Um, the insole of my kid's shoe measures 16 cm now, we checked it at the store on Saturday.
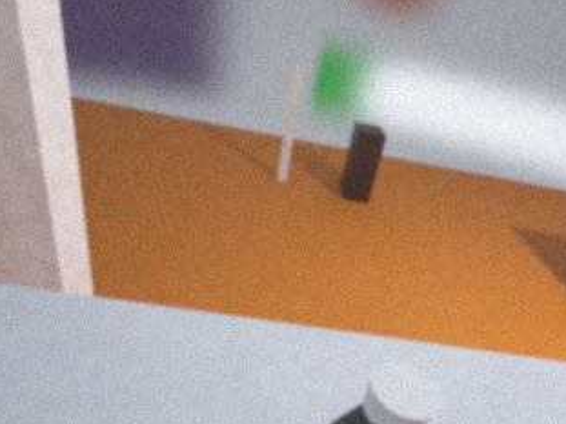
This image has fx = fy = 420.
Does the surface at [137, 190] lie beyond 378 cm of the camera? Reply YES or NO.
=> NO
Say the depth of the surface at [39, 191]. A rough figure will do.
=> 112 cm
